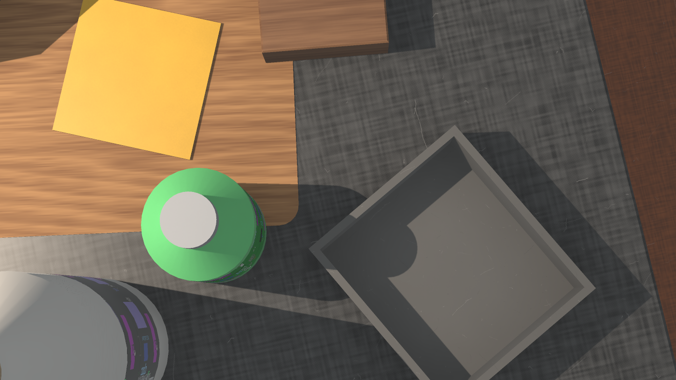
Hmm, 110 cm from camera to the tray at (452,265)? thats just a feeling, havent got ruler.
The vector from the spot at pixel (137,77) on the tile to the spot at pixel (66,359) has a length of 30 cm.
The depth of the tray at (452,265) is 86.7 cm.
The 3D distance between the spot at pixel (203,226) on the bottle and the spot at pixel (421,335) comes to 19.6 cm.
